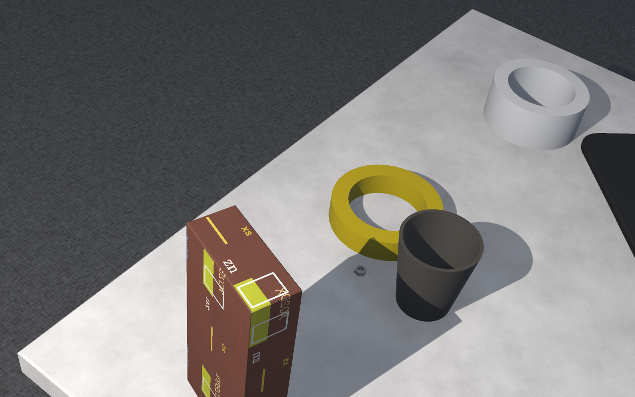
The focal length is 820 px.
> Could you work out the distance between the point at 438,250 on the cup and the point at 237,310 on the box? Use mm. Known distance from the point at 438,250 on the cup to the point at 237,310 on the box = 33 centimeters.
The straight-line distance between the point at 438,250 on the cup and the point at 237,310 on the box is 330 millimeters.
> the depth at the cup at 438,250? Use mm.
Along the camera's viewing axis, the cup at 438,250 is 858 millimeters out.
